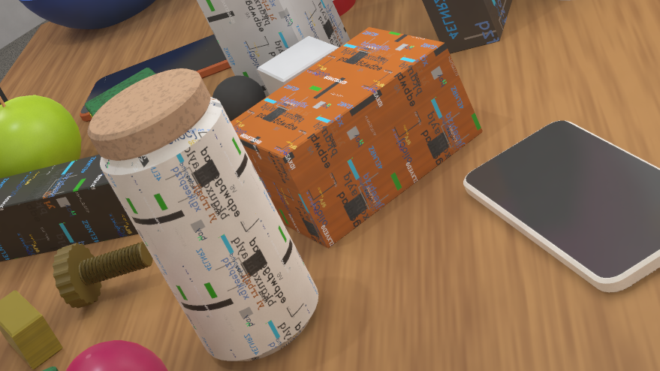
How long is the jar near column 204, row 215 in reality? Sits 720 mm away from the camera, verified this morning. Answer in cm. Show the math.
Depth = 72.0 cm (given)
Edge pixels: (131, 85), (281, 347)
Size in the image = sqrt((281 - 131)**2 + (347 - 85)**2) = 302 px
Focal length ~ 1180 px
Actual size = depth * size in the image / focal length = 72.0 * 302 / 1180 = 18.4 cm
